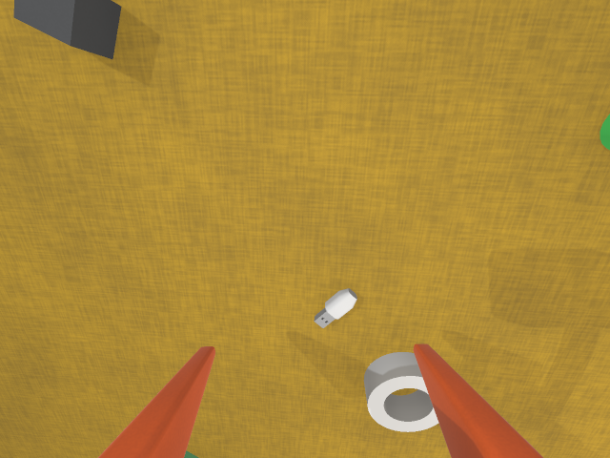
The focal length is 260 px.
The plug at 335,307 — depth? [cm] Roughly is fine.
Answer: 16 centimeters
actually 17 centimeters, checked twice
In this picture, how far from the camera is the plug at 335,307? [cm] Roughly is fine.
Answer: 17 centimeters
